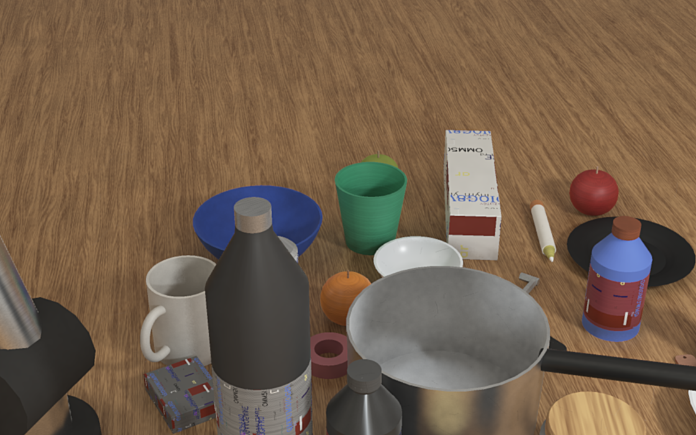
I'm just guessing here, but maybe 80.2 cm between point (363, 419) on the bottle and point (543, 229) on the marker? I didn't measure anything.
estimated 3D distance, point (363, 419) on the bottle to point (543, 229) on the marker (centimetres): 53.6
